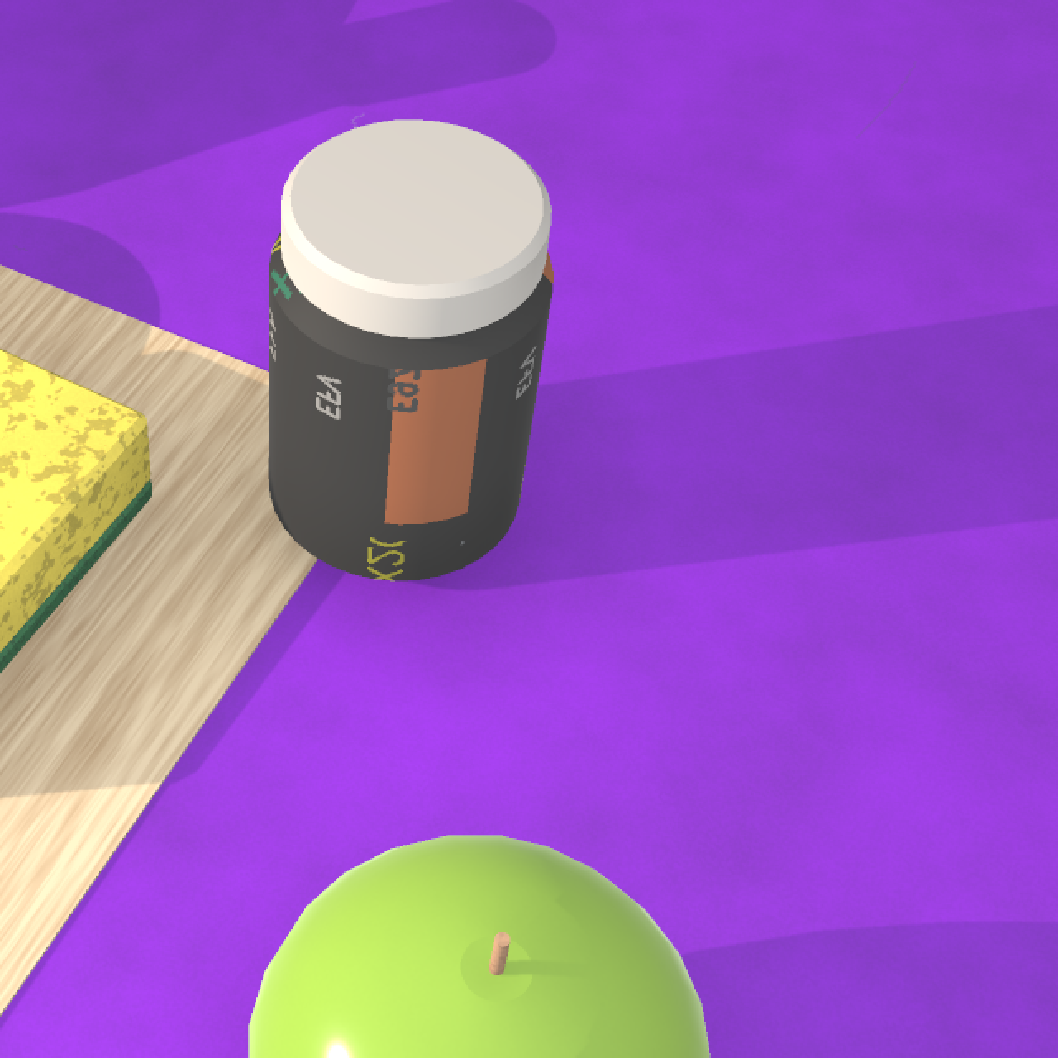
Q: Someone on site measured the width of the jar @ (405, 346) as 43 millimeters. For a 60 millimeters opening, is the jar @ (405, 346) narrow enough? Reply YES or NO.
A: YES
